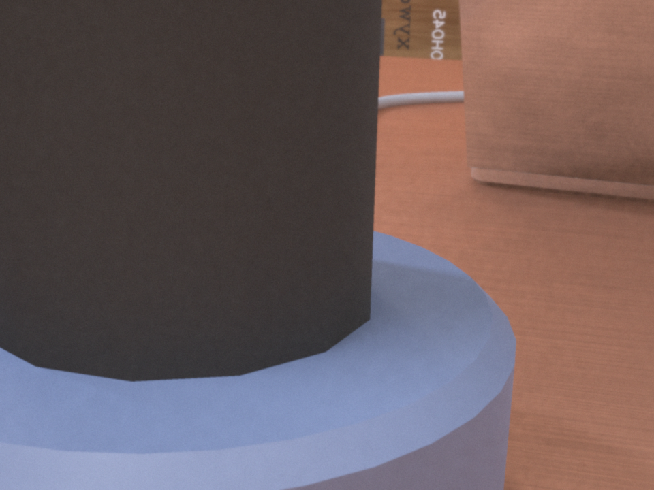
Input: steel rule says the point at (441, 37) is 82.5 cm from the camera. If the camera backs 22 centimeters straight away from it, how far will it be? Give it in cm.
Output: 104.5 centimeters
